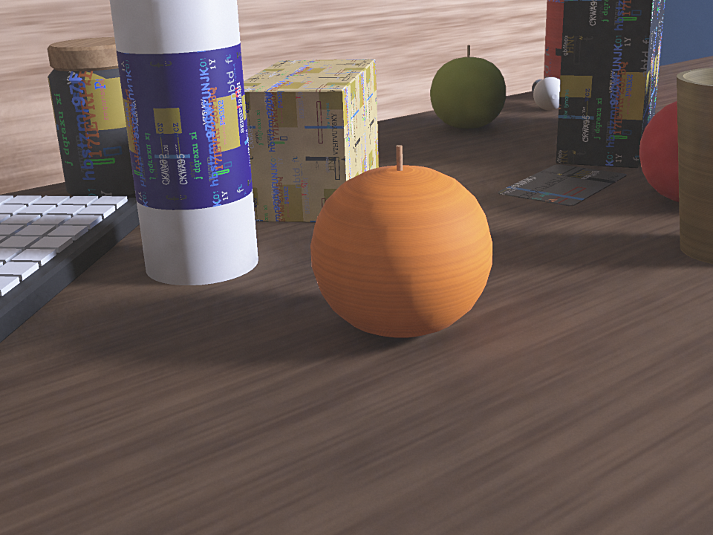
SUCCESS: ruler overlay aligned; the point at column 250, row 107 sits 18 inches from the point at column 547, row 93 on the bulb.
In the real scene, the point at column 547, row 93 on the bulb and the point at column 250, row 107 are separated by 18 inches, point to point.
